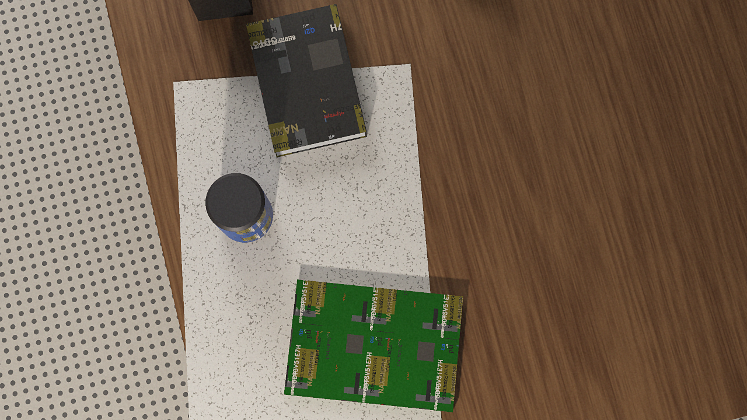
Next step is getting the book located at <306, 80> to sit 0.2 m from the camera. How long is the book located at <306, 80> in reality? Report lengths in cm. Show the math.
Depth ≈ 138.2 cm
Edge pixels: (291, 14), (321, 146)
Apparent size = √((321 − 291)² + (146 − 14)²) = 135 px
Focal length ≈ 1030 px
Physical size = depth × apparent size / focal length = 138.2 × 135 / 1030 = 18.1 cm
